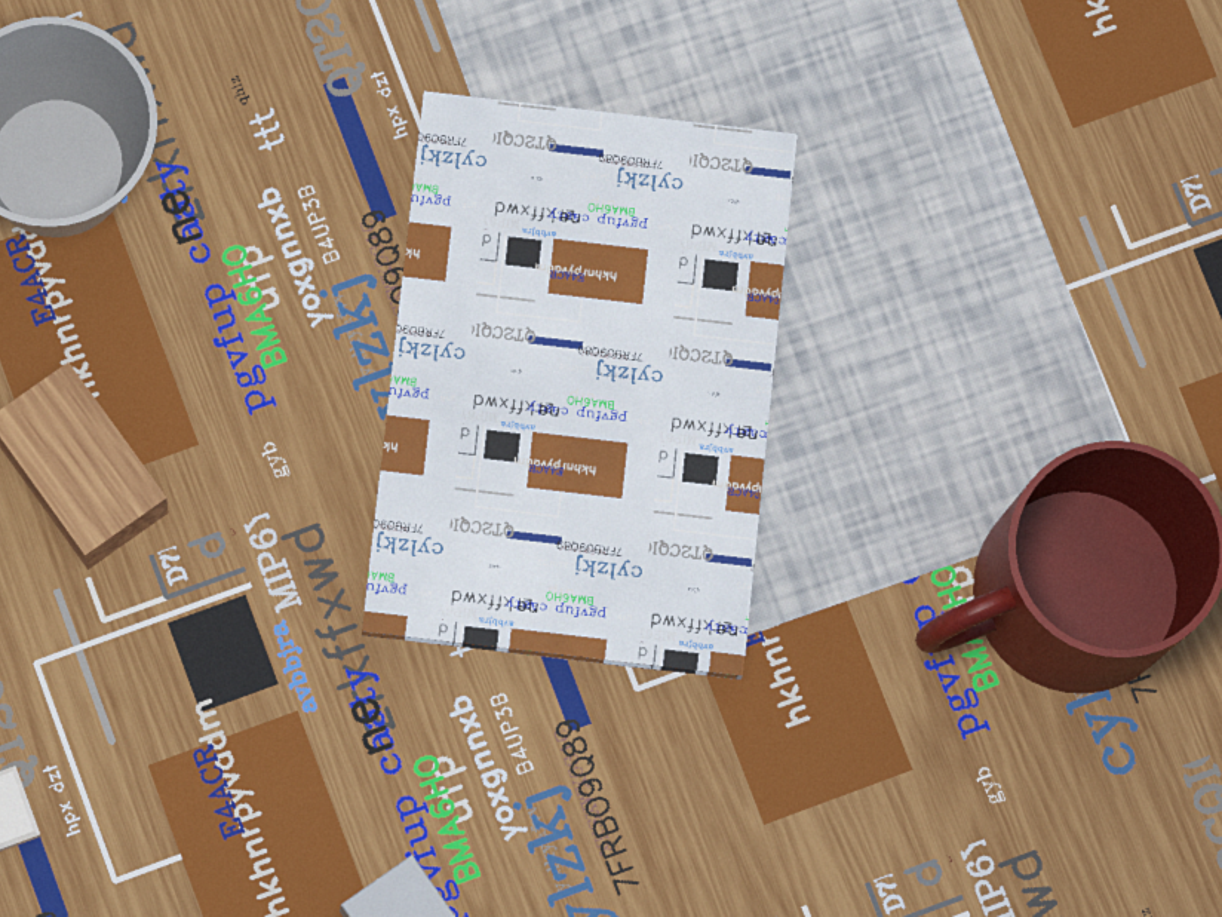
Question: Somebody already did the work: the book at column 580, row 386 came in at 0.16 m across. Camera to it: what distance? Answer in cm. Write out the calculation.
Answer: Real size ≈ 16.0 cm, as given
Edges: (394, 363), (768, 406)
Size in the image = √((768 - 394)² + (406 - 363)²) = 376 px
Focal length ≈ 5390 px
Depth = focal length · real size / size in the image = 5390 · 16.0 / 376 = 229.4 cm
